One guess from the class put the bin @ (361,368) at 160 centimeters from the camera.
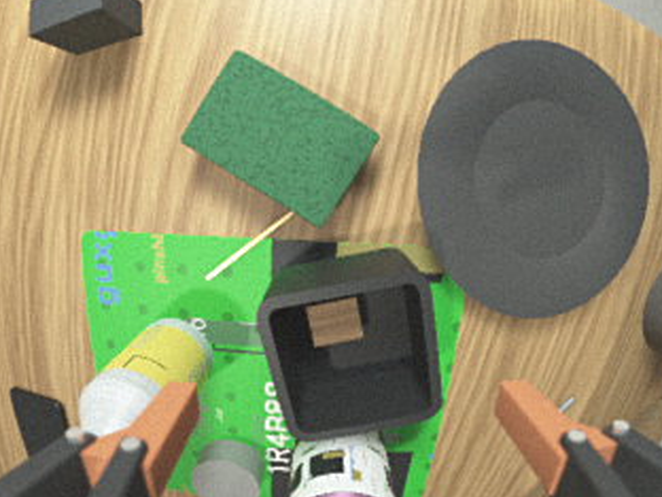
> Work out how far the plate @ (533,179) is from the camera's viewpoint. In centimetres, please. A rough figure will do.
28 centimeters
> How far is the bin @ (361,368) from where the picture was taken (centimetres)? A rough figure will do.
31 centimeters
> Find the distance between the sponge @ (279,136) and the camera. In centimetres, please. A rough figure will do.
24 centimeters
